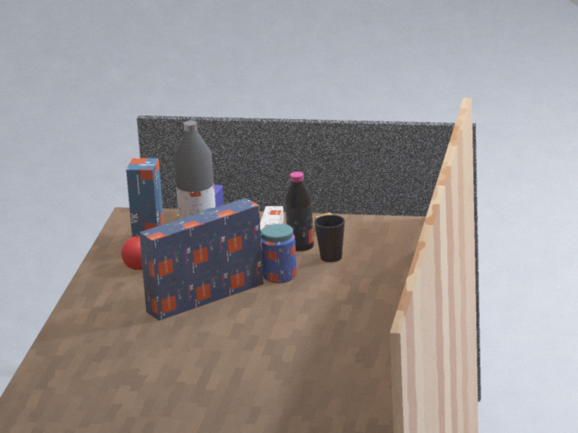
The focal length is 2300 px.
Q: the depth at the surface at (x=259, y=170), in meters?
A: 5.89 m.
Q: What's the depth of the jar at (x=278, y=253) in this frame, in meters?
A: 5.2 m.
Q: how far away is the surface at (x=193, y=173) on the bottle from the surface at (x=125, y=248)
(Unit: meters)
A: 0.24 m.
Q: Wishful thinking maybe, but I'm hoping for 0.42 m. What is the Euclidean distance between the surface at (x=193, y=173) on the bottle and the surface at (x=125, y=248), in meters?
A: 0.24 m.
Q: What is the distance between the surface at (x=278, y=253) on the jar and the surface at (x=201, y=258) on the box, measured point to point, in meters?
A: 0.19 m.
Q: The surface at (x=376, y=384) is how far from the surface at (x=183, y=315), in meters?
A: 0.55 m.
